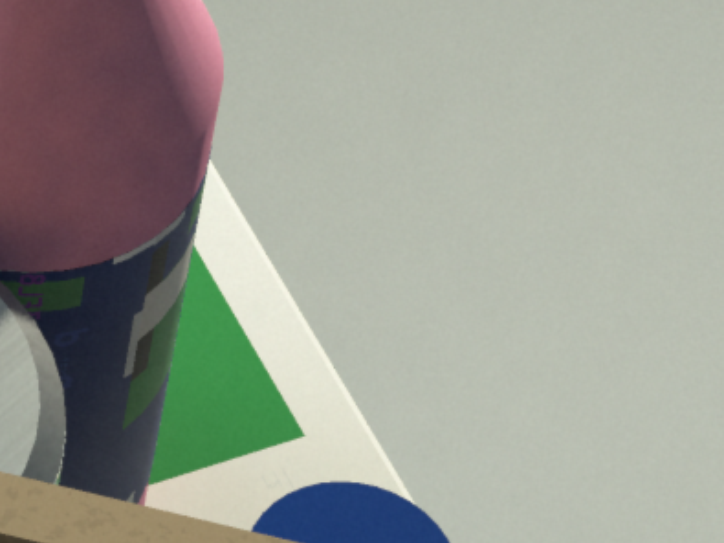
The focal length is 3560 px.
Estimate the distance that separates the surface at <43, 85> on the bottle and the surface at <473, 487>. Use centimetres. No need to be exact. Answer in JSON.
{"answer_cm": 103}
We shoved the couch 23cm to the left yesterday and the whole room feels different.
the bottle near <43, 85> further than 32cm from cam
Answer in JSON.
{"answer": true}
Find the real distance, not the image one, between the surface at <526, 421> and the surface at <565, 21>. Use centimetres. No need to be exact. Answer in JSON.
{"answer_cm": 25}
